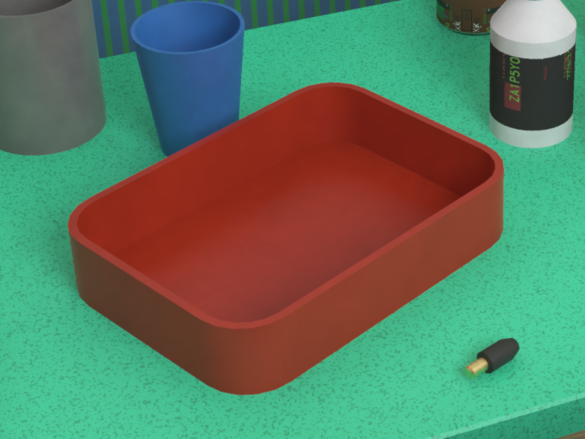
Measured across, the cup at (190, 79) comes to 71 mm.
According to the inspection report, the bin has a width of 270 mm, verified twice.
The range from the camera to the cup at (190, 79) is 1145 mm.
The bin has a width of 270 mm.
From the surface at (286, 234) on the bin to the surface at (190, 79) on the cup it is 132 mm.
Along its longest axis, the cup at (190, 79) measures 102 mm.
